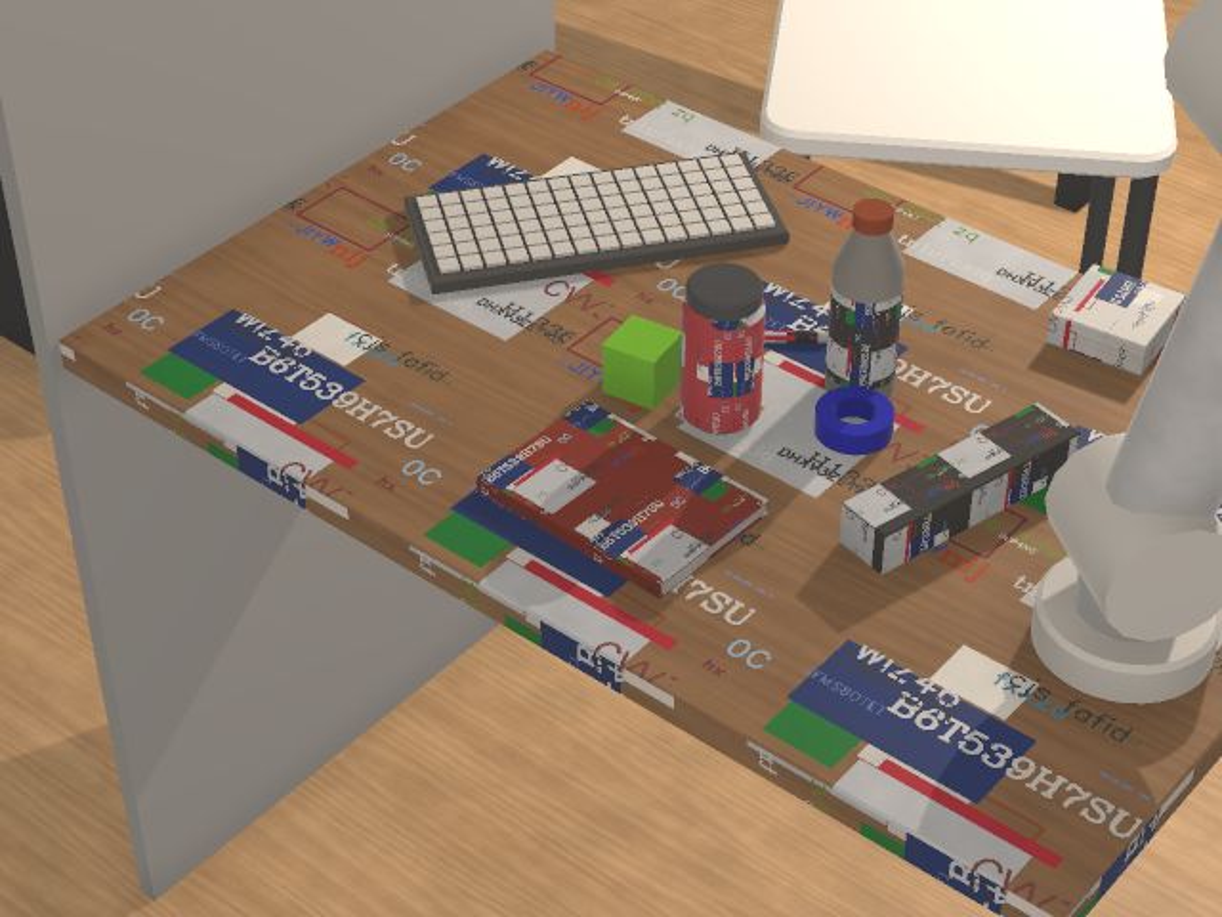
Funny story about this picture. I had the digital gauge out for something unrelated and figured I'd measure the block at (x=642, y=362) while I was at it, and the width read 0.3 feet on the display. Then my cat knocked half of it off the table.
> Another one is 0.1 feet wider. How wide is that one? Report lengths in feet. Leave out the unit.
0.4
